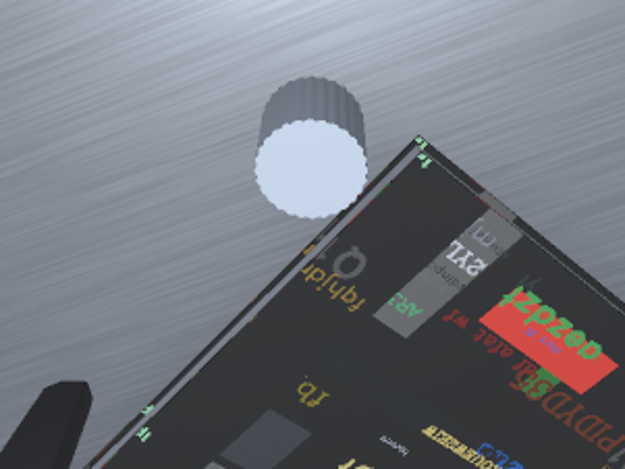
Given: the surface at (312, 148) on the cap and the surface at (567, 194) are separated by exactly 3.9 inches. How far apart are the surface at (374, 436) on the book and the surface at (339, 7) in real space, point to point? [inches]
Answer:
6.7 inches
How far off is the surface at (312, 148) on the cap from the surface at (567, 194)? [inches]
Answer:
3.9 inches
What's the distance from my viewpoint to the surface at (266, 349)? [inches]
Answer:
12.1 inches
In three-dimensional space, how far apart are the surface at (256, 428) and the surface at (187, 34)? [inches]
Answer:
6.1 inches
